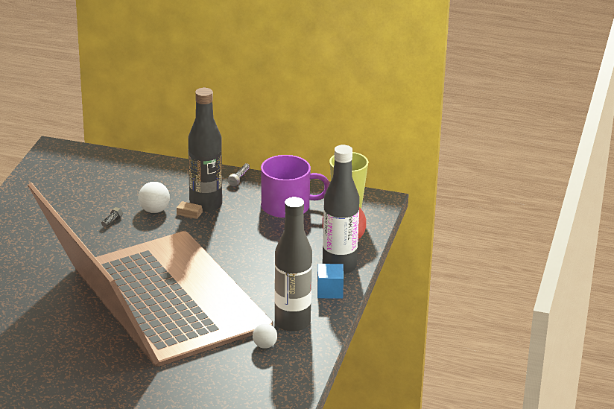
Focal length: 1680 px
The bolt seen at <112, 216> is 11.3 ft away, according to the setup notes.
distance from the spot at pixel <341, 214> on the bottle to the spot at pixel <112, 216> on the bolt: 1.7 ft
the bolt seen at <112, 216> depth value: 11.3 ft
